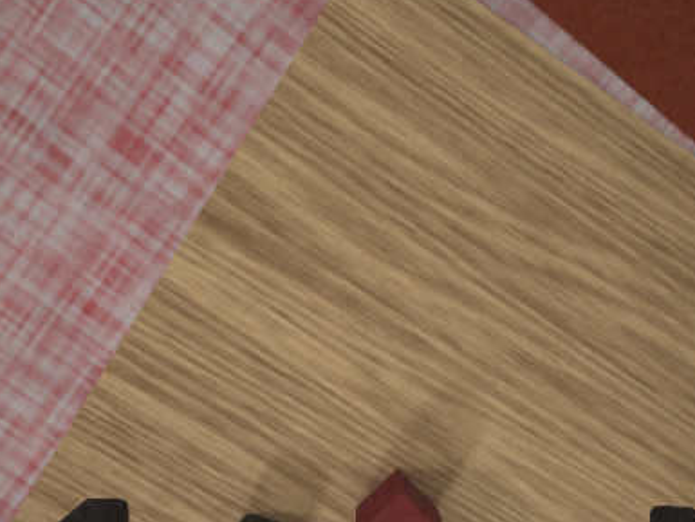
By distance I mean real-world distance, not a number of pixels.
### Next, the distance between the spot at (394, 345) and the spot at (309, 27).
164 millimetres

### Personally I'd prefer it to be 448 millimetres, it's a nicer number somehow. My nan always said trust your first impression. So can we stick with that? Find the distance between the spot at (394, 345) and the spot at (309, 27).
164 millimetres

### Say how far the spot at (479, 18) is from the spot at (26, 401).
303 millimetres

